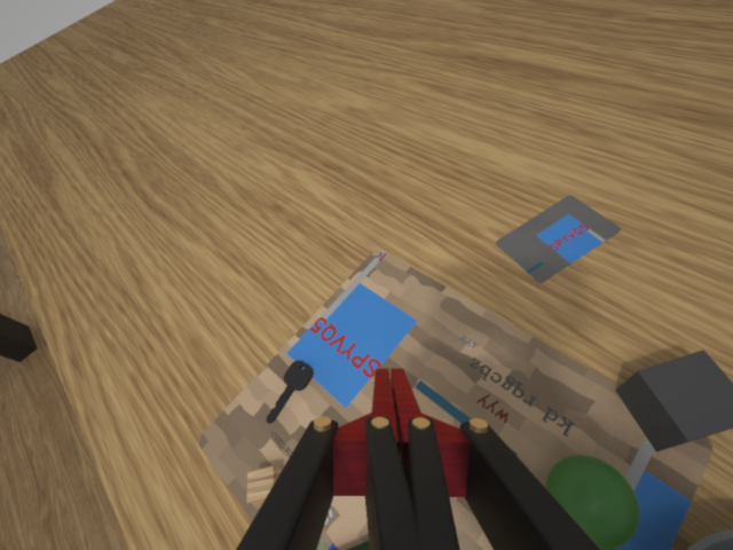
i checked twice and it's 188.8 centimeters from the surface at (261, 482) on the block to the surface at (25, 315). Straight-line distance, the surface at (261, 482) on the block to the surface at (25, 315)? 188.8 centimeters
